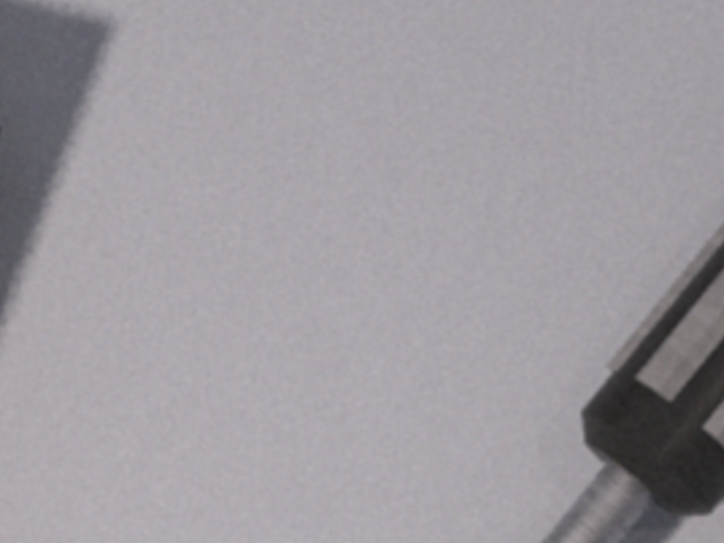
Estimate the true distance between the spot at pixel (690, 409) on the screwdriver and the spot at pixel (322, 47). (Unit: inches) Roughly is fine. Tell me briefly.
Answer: Just about 3 in.
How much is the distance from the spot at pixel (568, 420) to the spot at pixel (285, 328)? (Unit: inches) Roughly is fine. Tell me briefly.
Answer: It comes to 2 in.
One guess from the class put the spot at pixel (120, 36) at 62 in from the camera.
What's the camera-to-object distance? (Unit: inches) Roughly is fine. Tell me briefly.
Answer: The camera is 9 in from the spot at pixel (120, 36).
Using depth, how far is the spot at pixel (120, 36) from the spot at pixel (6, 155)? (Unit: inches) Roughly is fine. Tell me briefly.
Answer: That's roughly 1 in.
